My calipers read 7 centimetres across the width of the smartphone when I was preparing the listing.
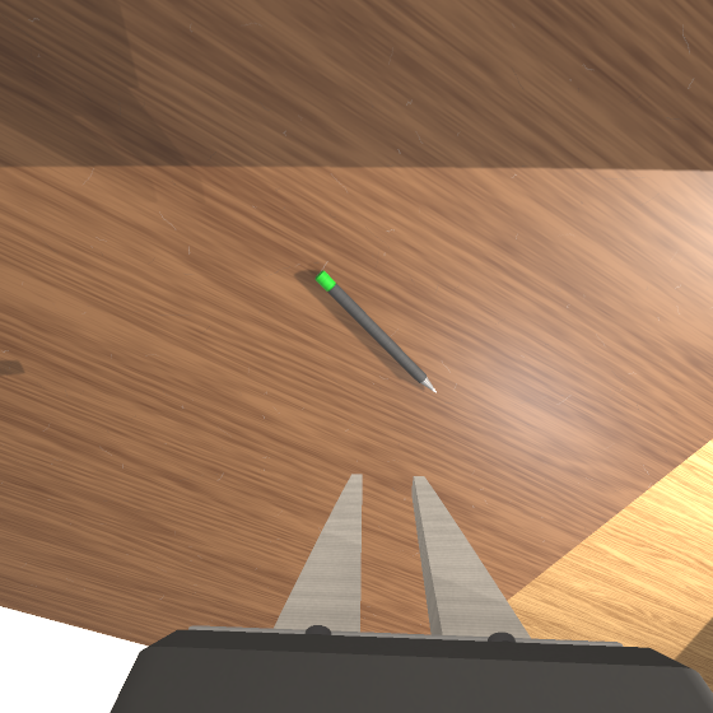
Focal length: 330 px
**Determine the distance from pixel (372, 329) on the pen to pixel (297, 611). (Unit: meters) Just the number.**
0.151

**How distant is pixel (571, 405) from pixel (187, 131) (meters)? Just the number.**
0.289

